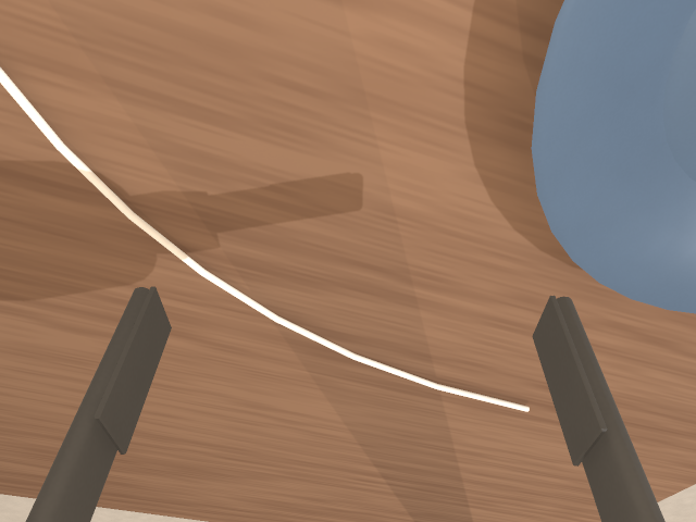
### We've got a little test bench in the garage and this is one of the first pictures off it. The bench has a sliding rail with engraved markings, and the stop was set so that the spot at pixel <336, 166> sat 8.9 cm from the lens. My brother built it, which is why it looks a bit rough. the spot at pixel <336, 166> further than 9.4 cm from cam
Nope.

